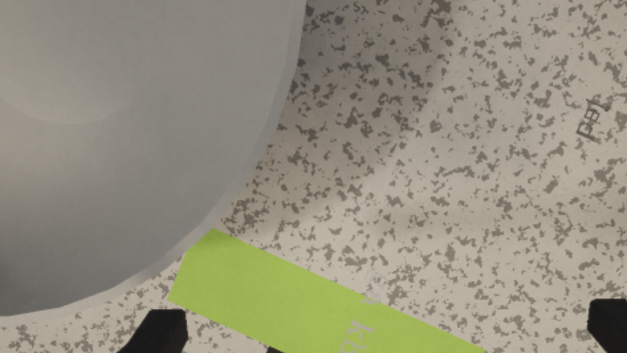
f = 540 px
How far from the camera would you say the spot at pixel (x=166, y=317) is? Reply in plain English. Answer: The distance from the camera to the spot at pixel (x=166, y=317) is 130 millimetres.
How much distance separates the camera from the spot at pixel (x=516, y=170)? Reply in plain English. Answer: The distance from the camera to the spot at pixel (x=516, y=170) is 191 millimetres.
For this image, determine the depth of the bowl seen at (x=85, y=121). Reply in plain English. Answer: Seen from the camera, the bowl seen at (x=85, y=121) lies at a depth of 202 millimetres.
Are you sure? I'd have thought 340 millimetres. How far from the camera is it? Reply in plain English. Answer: The bowl seen at (x=85, y=121) is at a depth of 202 millimetres.
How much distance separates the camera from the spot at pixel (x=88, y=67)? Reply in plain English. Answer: The camera sees the spot at pixel (x=88, y=67) at a depth of 200 millimetres.
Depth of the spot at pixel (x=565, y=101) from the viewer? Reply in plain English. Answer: The distance from the camera to the spot at pixel (x=565, y=101) is 186 millimetres.
